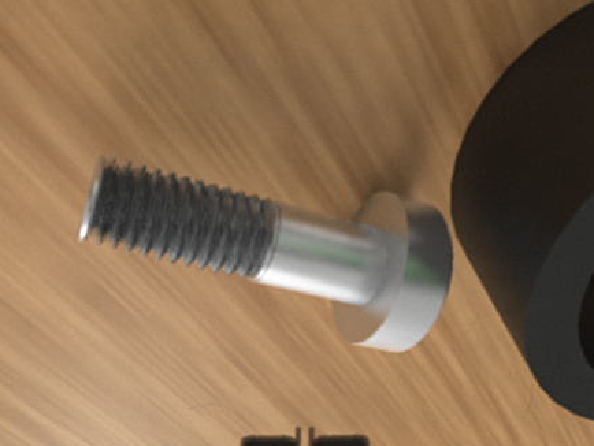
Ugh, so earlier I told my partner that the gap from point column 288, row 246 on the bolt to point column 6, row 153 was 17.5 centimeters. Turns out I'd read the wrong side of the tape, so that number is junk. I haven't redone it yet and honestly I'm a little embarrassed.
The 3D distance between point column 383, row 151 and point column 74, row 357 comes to 10.7 centimeters.
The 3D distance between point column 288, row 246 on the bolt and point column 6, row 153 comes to 6.8 centimeters.
